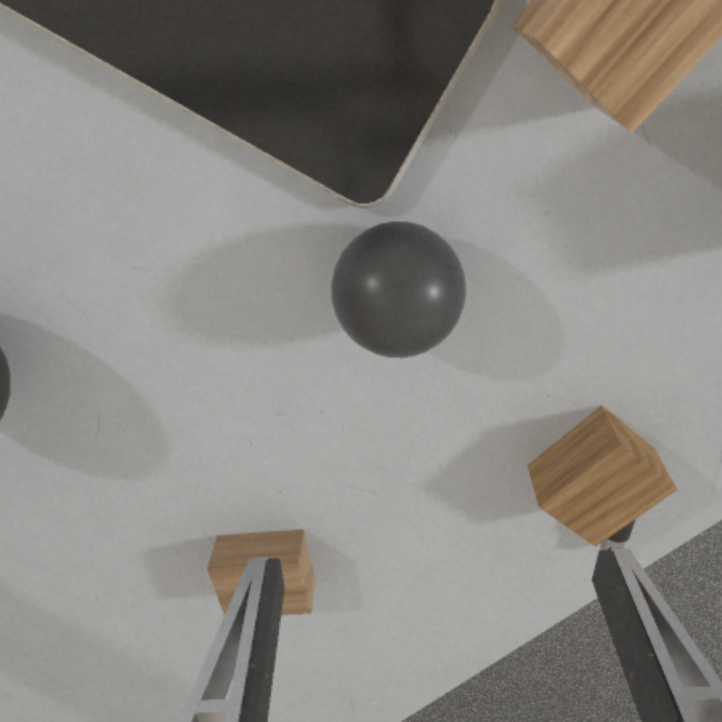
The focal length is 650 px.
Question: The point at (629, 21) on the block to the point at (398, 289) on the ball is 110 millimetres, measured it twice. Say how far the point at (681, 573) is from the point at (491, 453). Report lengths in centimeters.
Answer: 162.1 cm

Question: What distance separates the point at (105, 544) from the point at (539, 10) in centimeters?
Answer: 35.2 cm

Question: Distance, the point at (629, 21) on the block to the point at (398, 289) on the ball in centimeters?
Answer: 11 cm

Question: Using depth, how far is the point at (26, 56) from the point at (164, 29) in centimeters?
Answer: 5.9 cm

